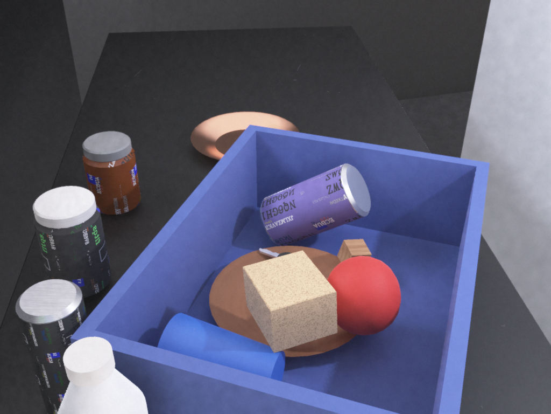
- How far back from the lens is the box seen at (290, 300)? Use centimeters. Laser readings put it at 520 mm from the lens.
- 52 centimetres
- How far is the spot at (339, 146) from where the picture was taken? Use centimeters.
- around 73.1 centimetres
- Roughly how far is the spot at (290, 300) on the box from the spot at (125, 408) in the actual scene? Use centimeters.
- around 17.5 centimetres
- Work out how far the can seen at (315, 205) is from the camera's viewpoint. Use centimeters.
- around 68.6 centimetres
